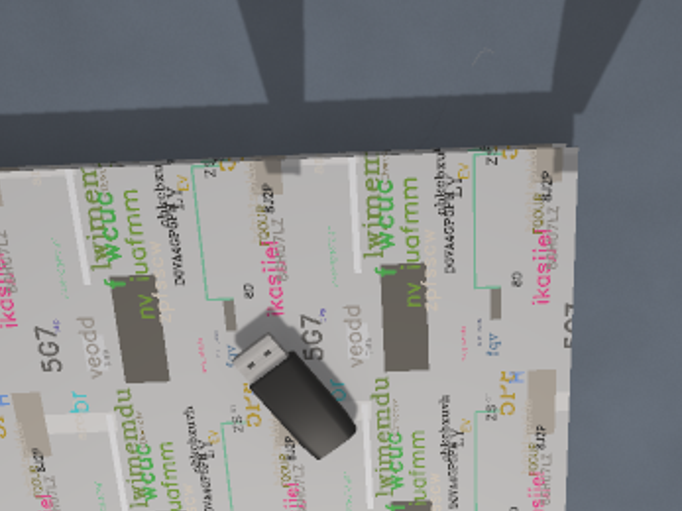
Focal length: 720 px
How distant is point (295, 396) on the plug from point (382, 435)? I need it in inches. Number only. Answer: 1.3
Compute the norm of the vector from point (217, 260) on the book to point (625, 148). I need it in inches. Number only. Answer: 4.9
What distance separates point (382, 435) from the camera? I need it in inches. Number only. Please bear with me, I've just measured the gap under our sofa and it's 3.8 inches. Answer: 8.7
